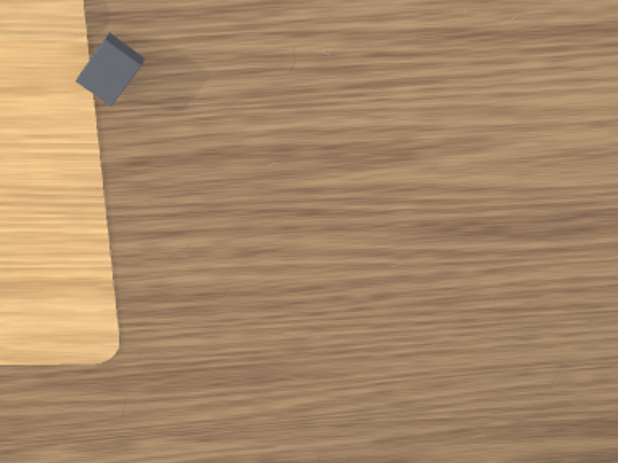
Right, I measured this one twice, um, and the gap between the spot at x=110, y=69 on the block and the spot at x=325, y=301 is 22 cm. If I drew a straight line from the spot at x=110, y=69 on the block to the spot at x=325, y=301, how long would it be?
22 cm
